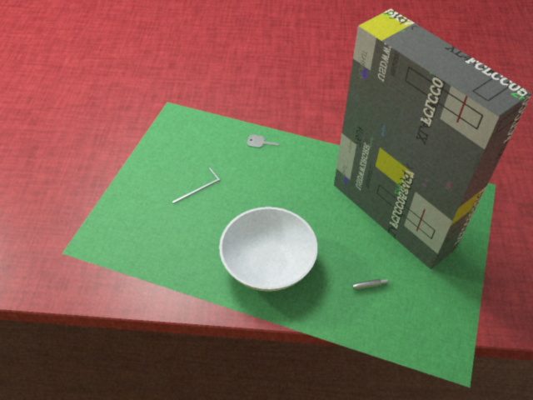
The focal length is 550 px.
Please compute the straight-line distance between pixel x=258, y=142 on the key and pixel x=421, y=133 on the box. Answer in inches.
~13.1 in

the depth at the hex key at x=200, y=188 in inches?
~33.5 in

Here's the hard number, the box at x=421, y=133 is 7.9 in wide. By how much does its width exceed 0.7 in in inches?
7.2 in

